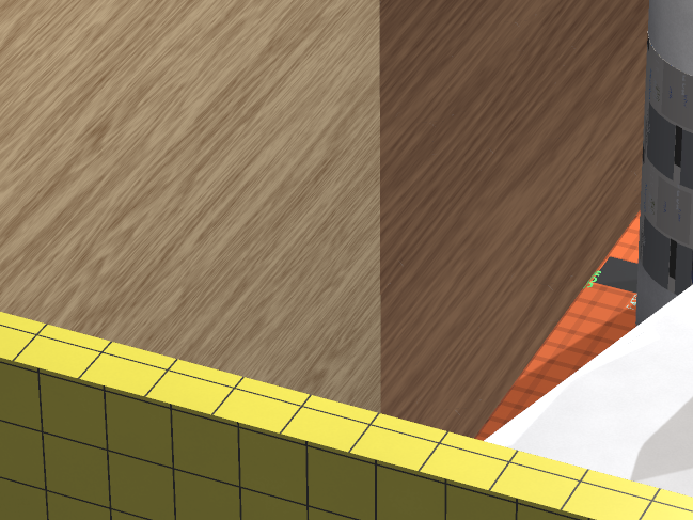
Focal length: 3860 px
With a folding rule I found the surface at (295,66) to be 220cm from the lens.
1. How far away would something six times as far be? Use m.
13.2 metres.
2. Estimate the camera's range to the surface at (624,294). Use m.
About 1.79 metres.
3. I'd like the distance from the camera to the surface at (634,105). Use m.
About 3.56 metres.
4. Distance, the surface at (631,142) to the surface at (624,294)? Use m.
About 1.73 metres.
